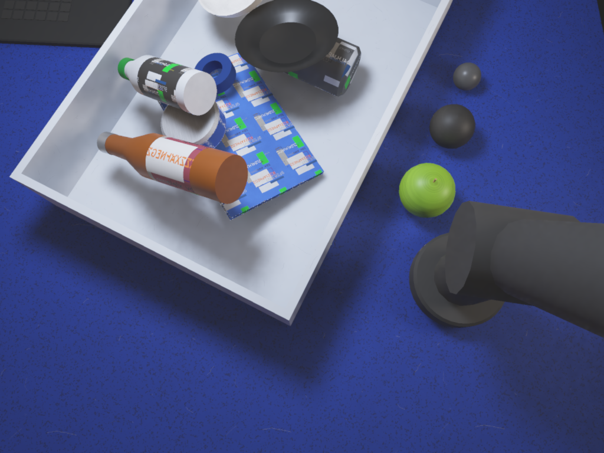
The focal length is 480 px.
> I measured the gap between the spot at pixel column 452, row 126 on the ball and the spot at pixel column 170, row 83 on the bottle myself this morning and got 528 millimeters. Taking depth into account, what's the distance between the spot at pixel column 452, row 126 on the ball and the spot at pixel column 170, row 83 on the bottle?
528 millimeters.
